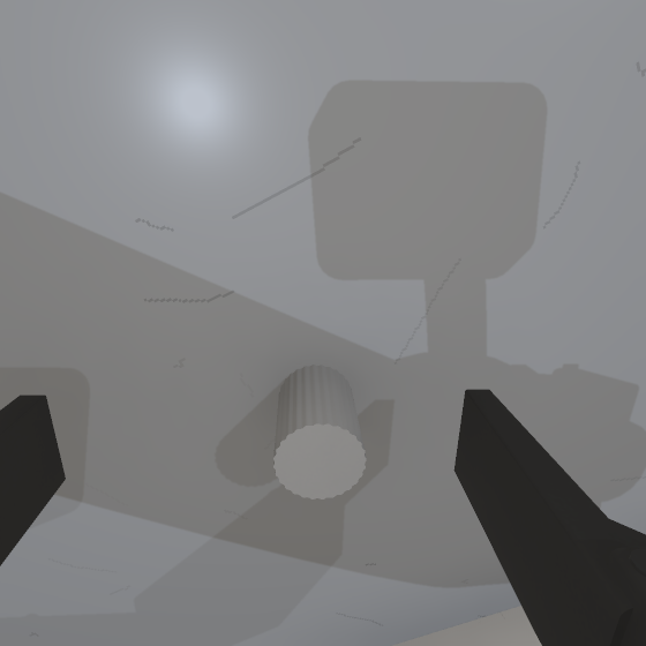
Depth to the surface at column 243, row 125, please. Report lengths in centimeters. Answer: 10.4 cm
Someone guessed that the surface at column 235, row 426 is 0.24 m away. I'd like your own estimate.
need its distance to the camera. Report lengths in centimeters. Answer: 13.5 cm
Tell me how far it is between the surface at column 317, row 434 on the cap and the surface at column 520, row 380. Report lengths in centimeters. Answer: 7.1 cm
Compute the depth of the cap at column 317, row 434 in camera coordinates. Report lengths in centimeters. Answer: 10.2 cm
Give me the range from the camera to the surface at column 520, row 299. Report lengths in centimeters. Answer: 12.4 cm
